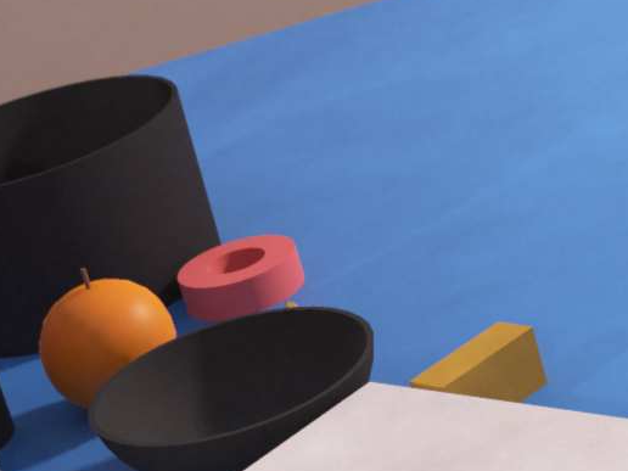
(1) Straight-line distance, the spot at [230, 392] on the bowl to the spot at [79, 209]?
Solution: 17.6 centimetres.
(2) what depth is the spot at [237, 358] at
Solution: 104.5 centimetres.
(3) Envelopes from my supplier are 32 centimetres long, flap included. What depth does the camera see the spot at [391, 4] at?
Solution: 166.6 centimetres.
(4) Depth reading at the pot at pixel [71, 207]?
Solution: 116.8 centimetres.
